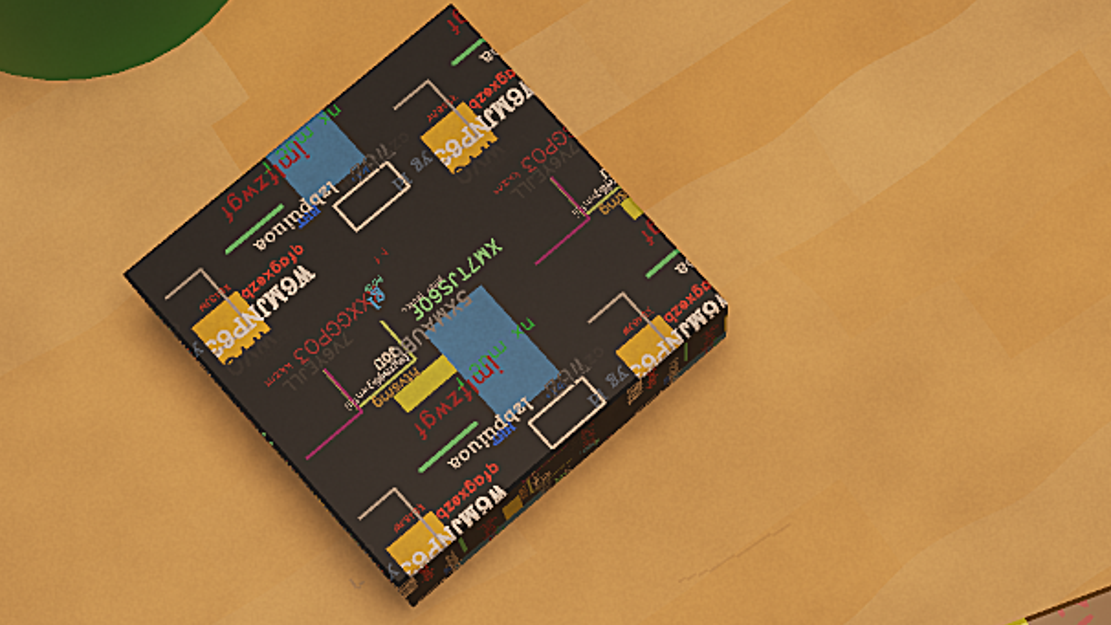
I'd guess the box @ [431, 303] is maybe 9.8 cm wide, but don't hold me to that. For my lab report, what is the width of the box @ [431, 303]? about 8.6 cm
